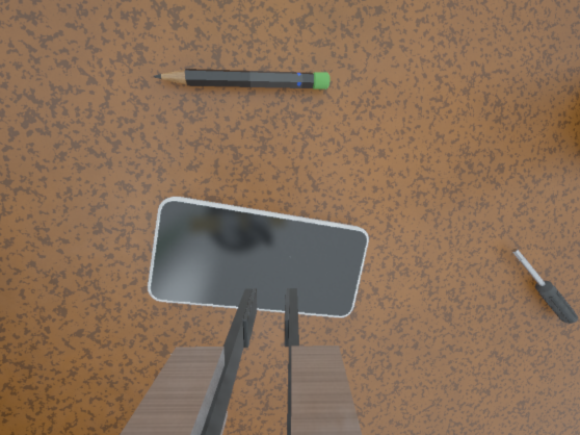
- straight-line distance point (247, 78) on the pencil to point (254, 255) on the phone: 4 inches
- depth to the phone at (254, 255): 7 inches
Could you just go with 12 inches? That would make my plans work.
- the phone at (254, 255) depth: 7 inches
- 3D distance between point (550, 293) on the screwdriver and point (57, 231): 14 inches
